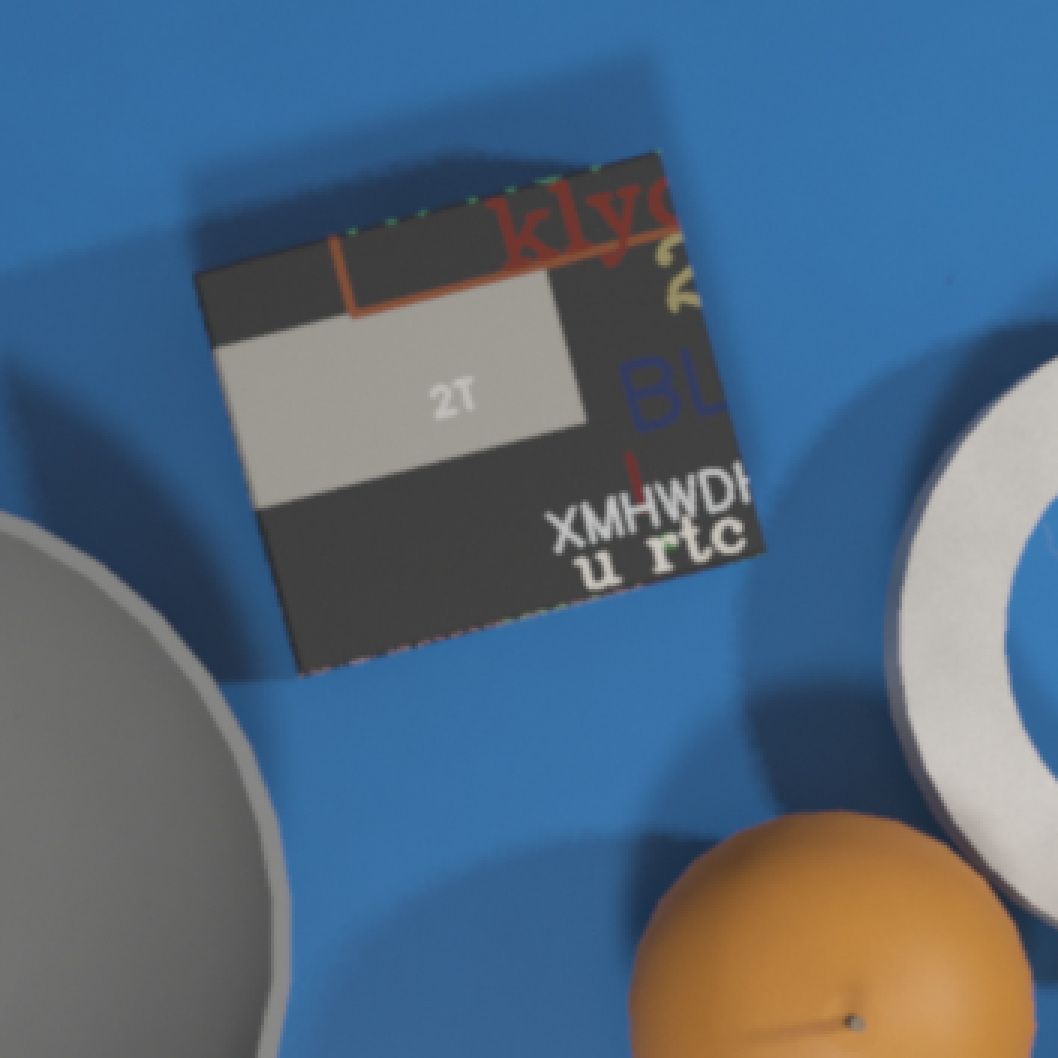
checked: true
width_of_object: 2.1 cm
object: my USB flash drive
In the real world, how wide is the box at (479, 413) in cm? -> 8.2 cm.
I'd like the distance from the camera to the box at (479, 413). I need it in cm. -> 90.3 cm.
